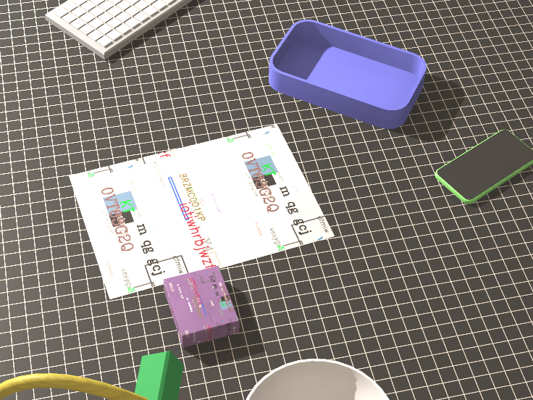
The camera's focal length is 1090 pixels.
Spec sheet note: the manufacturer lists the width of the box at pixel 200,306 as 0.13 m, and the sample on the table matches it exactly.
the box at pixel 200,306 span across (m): 0.13
